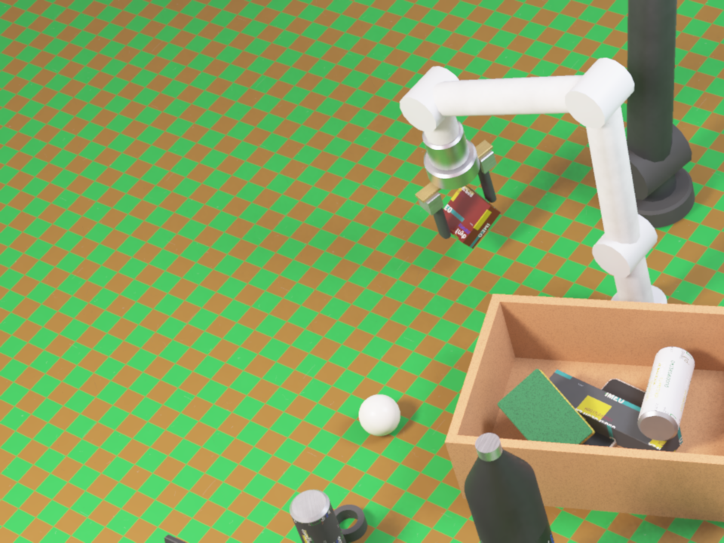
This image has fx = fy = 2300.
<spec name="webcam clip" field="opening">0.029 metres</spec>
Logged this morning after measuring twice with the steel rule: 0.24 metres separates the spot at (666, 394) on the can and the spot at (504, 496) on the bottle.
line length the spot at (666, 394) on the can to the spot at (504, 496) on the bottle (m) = 0.24
